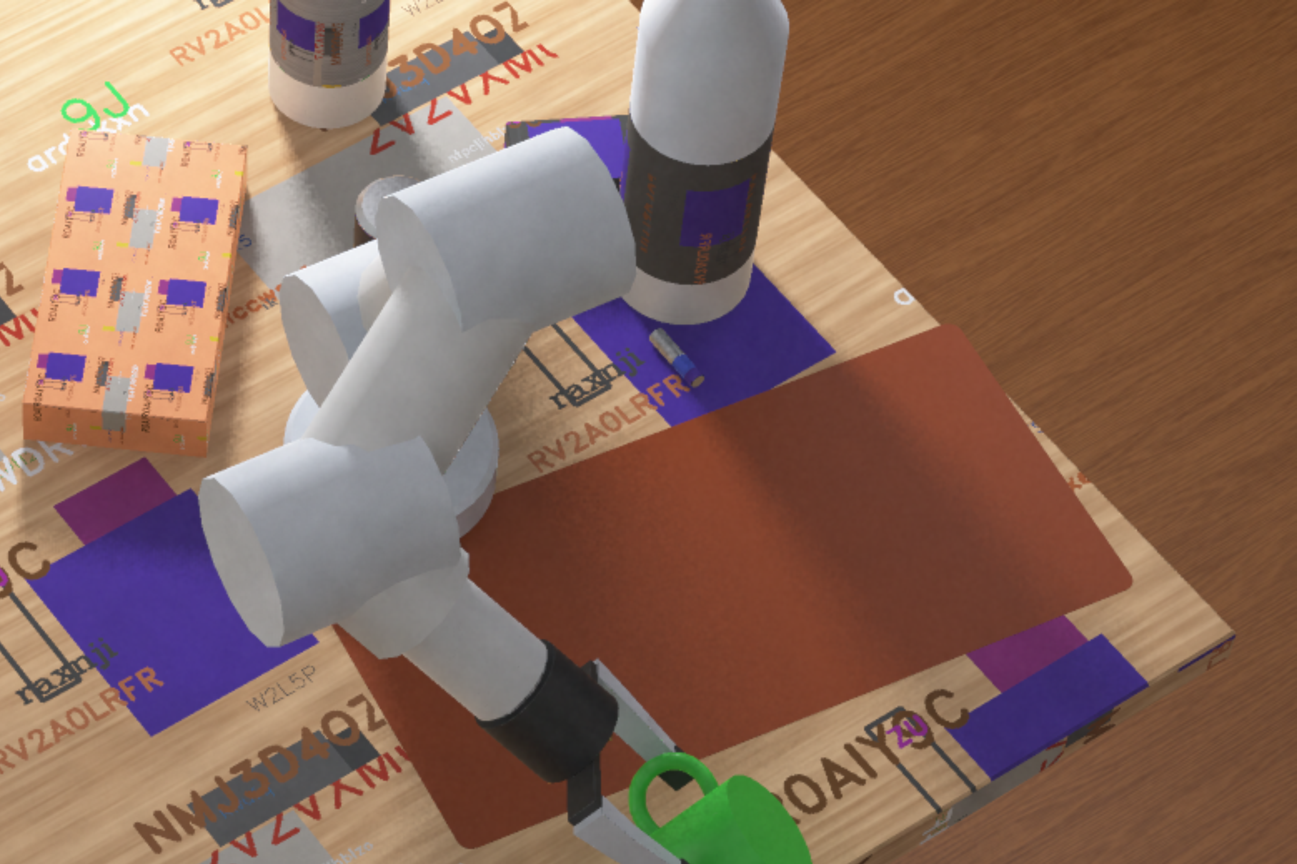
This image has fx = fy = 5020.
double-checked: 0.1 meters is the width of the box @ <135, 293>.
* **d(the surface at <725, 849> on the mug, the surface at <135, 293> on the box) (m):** 0.49
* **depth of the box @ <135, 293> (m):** 2.7
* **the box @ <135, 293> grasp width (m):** 0.1
